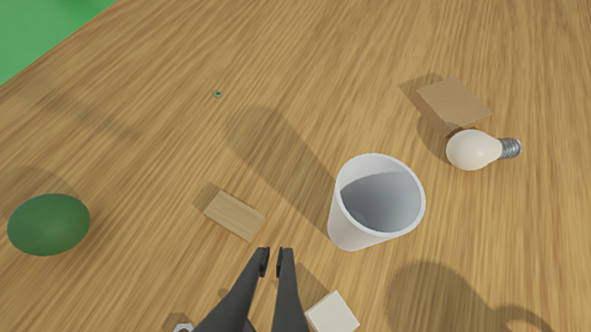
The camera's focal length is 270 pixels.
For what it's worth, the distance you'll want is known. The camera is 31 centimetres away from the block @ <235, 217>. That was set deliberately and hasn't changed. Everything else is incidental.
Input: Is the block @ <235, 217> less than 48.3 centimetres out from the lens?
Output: yes
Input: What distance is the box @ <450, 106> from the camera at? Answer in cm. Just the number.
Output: 40.3
